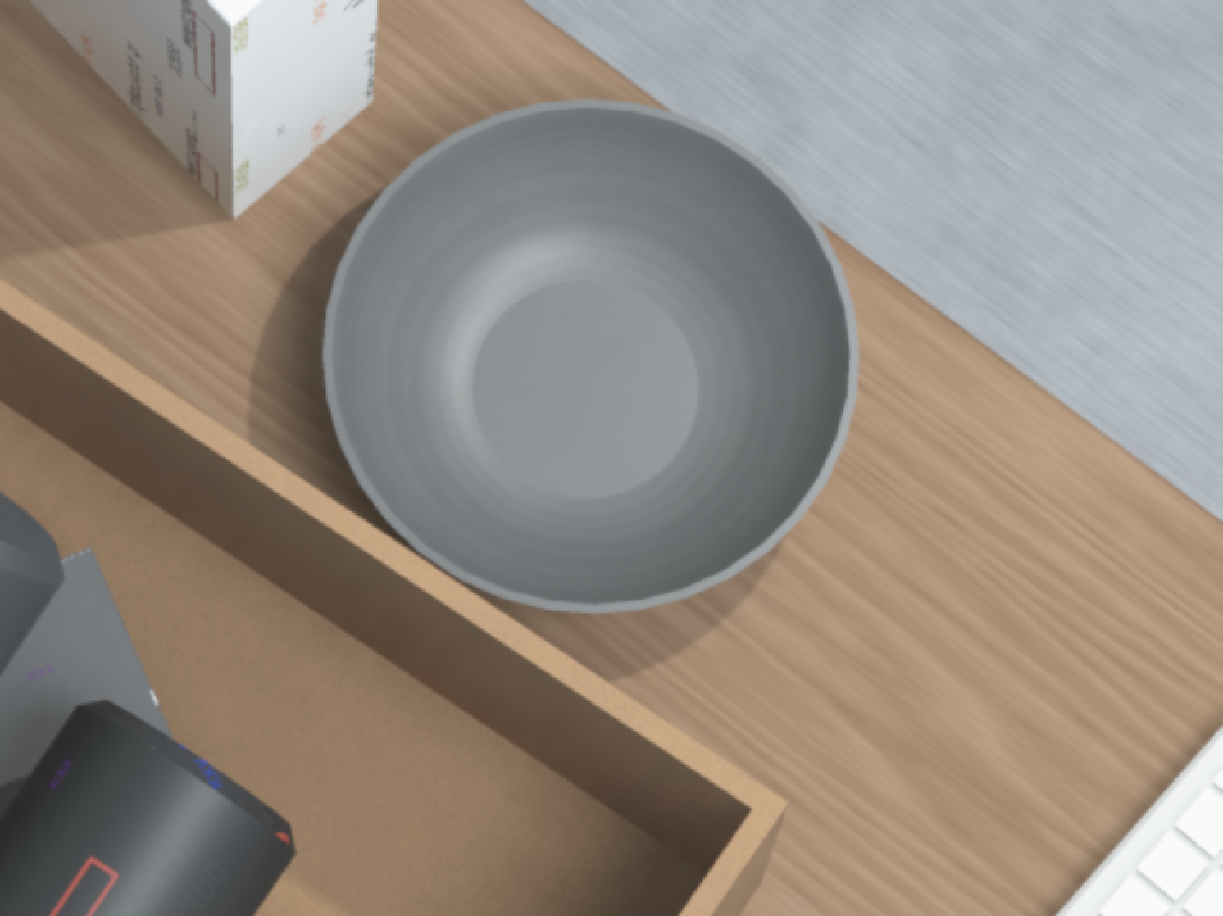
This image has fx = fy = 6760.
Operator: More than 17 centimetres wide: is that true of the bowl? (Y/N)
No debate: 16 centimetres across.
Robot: N
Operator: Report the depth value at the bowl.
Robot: 207 centimetres
